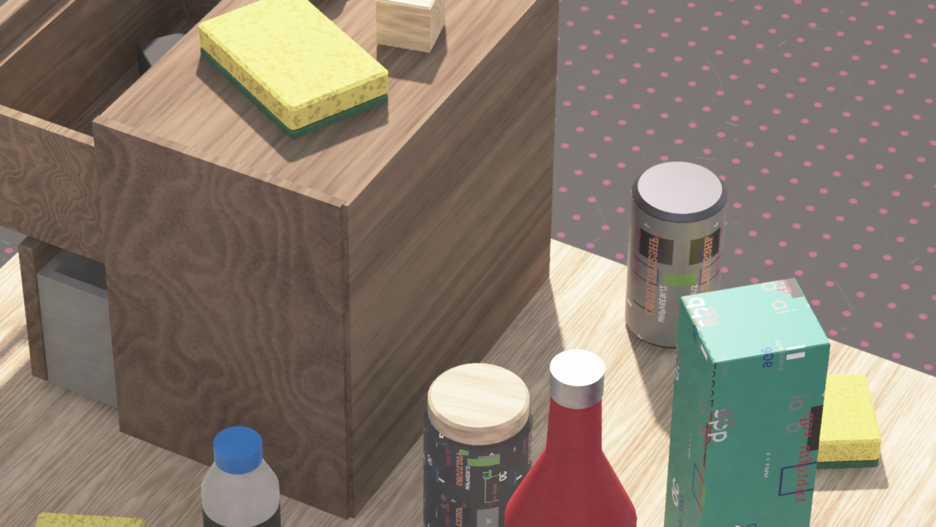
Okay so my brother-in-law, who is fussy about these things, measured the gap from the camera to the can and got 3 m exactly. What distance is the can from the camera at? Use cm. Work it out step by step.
Depth: about 300.0 cm, as given
No estimate is needed, so the answer is 300.0 cm.
